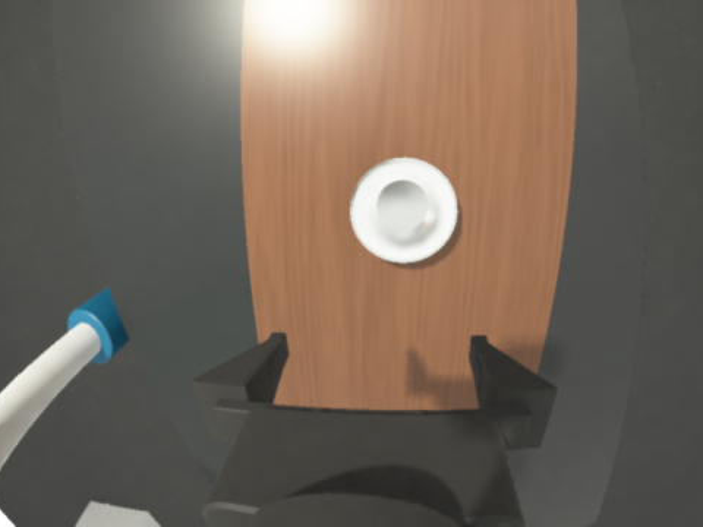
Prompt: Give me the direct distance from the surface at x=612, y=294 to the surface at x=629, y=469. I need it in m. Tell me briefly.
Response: Looks like 1.689 m.

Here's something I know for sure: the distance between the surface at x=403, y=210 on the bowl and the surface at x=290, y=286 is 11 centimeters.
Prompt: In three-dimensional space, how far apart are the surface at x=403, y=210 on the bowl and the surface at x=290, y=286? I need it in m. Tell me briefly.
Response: The answer is 0.11 m.

